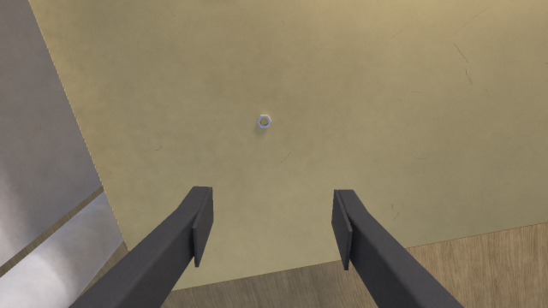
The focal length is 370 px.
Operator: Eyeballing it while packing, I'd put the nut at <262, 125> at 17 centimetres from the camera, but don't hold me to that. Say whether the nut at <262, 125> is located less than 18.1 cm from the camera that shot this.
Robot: No.
